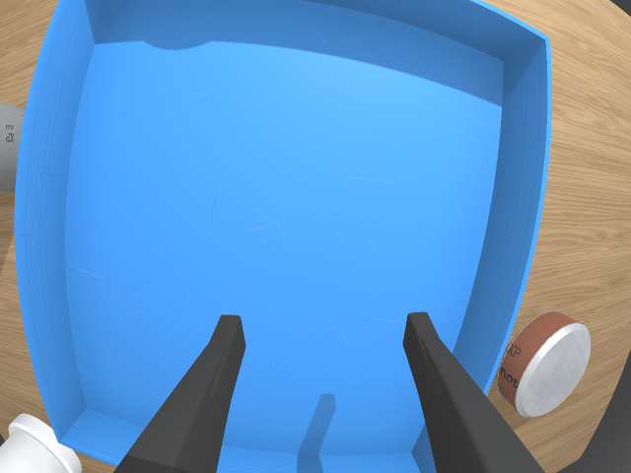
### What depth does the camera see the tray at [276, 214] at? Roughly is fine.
16 cm

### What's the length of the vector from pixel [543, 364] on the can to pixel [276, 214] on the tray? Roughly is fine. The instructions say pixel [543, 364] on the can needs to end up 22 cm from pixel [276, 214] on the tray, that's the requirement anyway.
21 cm

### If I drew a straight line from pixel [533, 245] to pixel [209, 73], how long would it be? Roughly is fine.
20 cm

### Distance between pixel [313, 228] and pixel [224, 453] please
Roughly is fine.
17 cm

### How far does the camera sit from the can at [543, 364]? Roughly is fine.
16 cm

